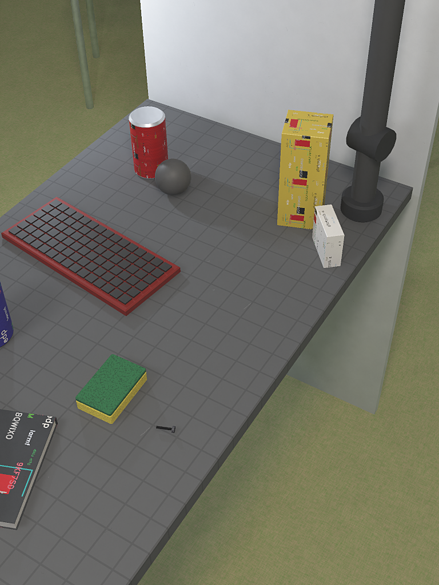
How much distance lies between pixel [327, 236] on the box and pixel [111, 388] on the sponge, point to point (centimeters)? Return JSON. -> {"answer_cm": 42.8}
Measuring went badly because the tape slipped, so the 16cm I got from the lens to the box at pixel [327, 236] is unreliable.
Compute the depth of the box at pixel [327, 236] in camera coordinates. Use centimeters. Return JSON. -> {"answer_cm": 129.9}
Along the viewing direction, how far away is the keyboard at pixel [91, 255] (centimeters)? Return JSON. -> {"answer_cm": 135.3}
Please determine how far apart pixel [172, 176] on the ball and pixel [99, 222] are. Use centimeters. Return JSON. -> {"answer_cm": 15.5}
